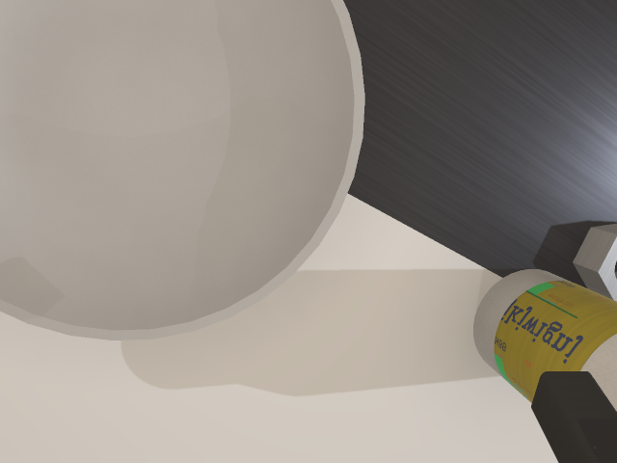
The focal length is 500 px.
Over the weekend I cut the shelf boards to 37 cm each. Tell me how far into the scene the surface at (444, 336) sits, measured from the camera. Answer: about 18.9 cm
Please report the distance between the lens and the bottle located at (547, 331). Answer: about 15.3 cm
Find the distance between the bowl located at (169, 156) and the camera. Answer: about 15.4 cm
